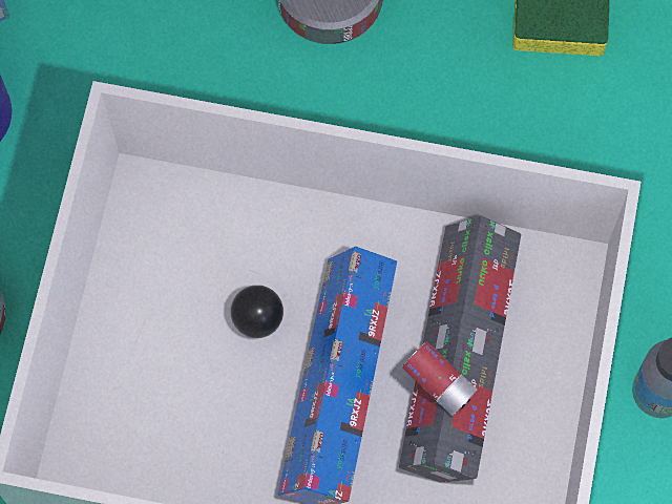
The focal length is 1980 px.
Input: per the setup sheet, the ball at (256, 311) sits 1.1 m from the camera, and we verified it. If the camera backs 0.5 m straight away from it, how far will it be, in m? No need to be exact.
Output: Going by the figure you gave, it's 1.6 m.
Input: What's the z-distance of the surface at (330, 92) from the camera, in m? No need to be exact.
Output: It's 1.2 m away.
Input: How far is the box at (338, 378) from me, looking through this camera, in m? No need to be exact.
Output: The depth is 1.1 m.
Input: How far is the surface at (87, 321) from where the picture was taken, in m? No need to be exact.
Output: The depth is 1.1 m.
